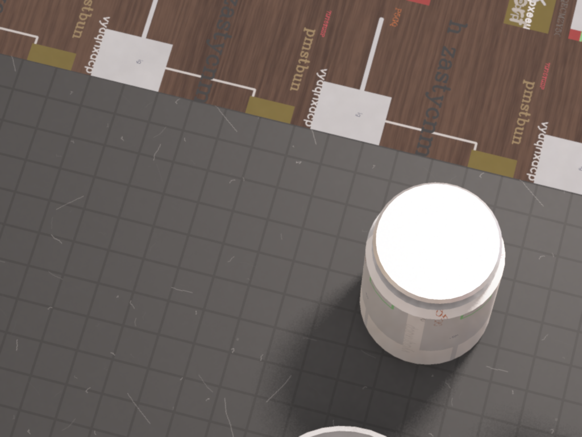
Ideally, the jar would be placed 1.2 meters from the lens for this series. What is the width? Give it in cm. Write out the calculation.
Distance from the camera ≈ 127.6 cm
Opposite edges: (365, 256), (497, 290)
Apparent size = √((497 - 365)² + (290 - 256)²) = 136 px
Focal length ≈ 2170 px
Actual size = distance from the camera · apparent size / focal length = 127.6 · 136 / 2170 = 8.0 cm
